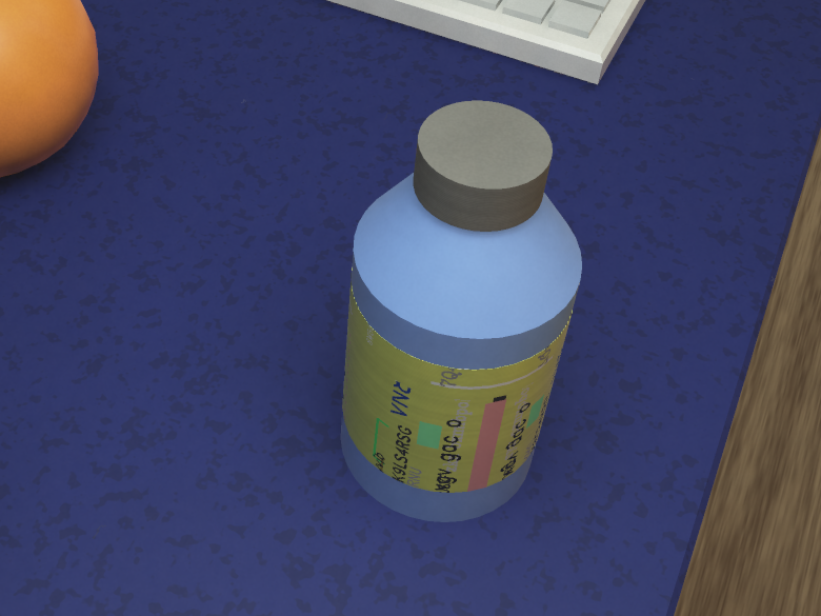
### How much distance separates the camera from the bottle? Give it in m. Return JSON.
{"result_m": 0.275}

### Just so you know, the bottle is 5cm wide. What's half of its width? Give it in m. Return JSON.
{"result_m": 0.025}

